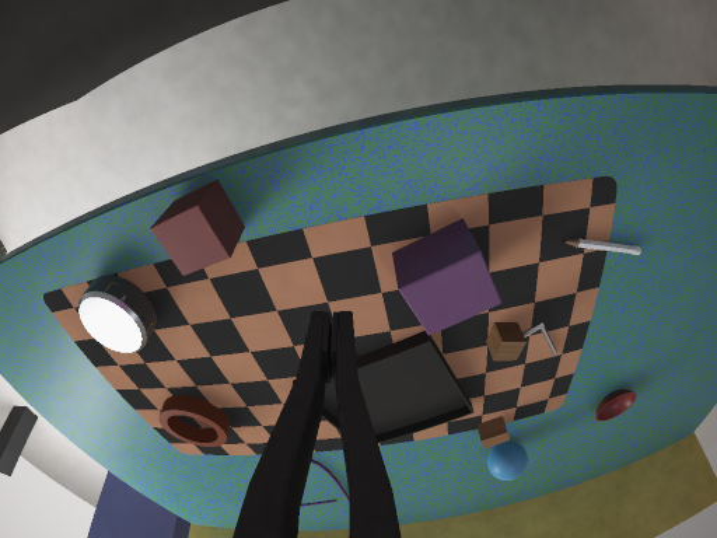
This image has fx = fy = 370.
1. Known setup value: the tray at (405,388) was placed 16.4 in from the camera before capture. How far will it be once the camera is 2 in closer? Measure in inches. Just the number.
14.4
